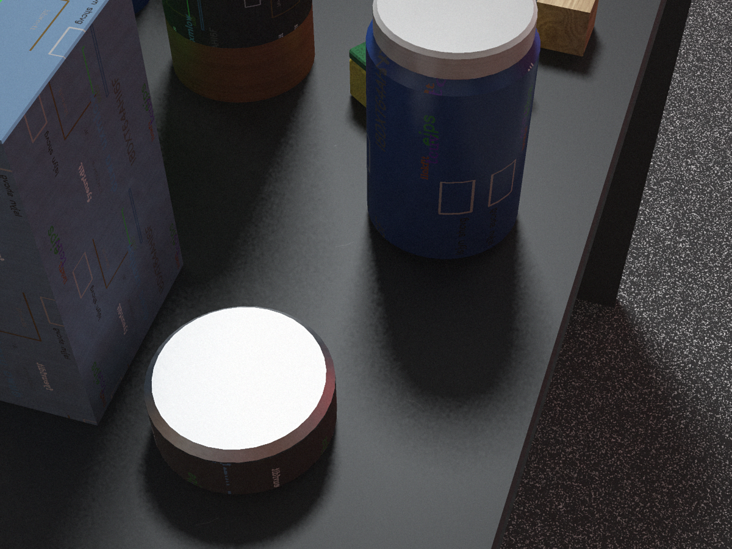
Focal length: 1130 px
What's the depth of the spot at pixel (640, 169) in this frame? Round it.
Around 144 cm.

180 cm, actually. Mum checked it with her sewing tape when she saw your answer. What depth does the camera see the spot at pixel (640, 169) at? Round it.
The stated value is 180 cm.

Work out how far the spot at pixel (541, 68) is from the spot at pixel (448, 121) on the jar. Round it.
Straight line: 25 cm.

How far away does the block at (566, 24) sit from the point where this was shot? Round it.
The depth is 86 cm.

